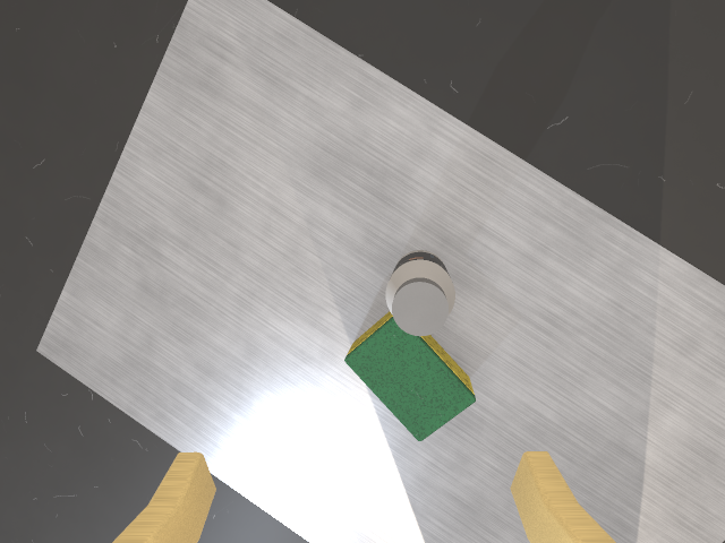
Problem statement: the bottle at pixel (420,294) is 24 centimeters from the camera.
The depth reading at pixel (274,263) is 39.2 centimeters.
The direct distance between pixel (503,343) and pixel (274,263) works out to 25.1 centimeters.
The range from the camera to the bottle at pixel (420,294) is 24 centimeters.
